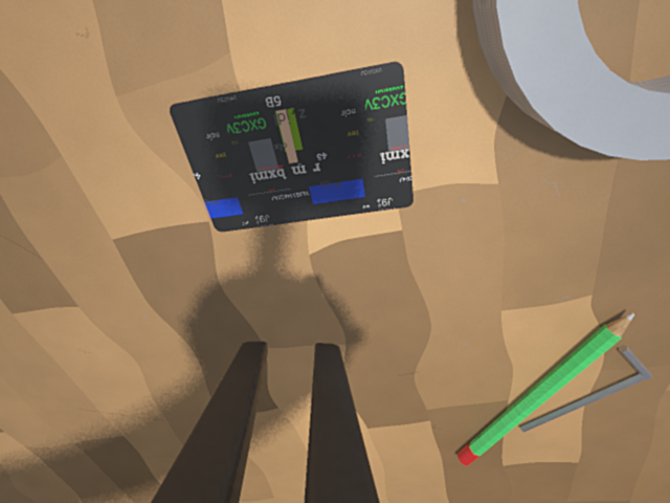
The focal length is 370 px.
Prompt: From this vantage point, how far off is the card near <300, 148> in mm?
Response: 142 millimeters from the camera.

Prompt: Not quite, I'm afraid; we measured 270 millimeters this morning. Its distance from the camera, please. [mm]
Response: 270 millimeters from the camera.

